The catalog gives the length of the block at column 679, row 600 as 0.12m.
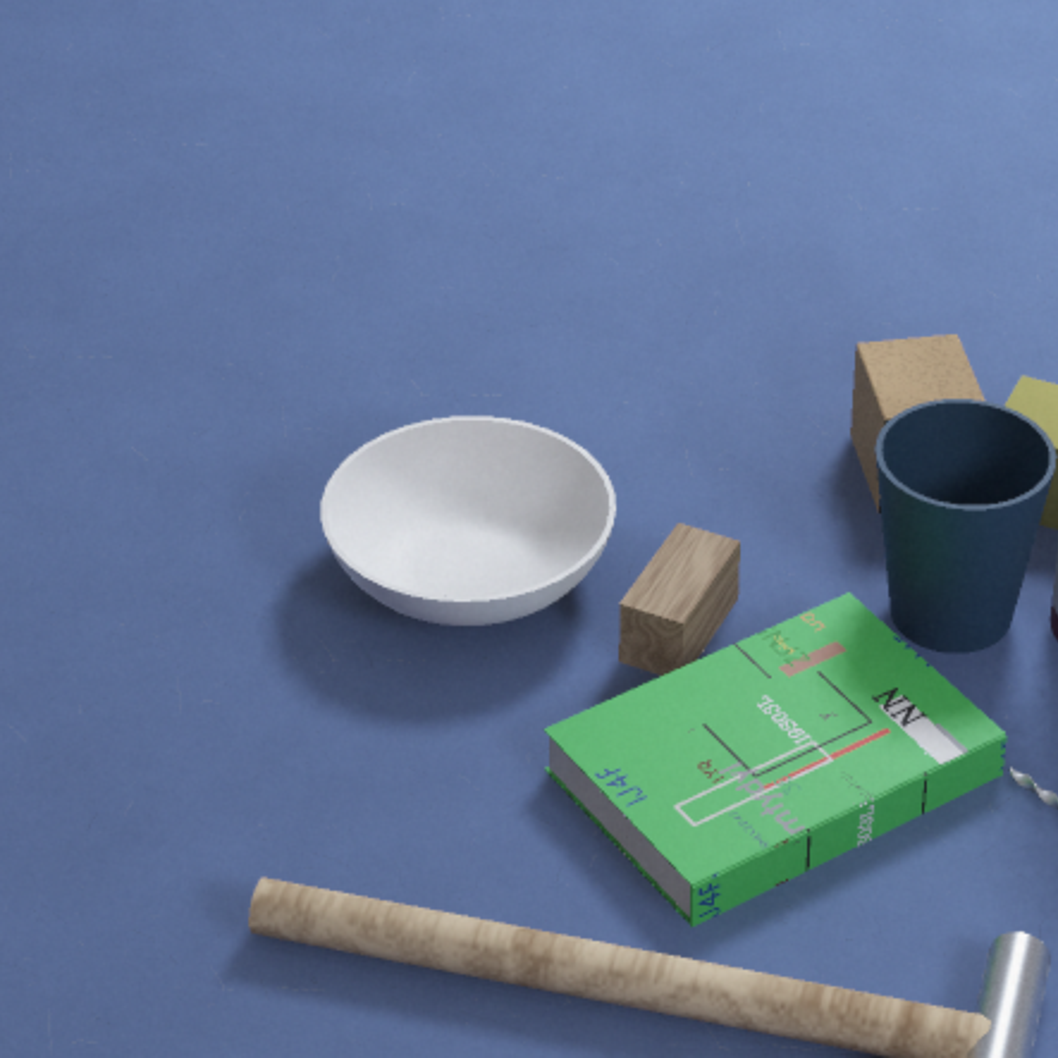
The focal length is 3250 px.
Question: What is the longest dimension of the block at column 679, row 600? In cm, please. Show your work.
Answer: Actual span = 12.0 cm, as given
Answer: 12.0 cm
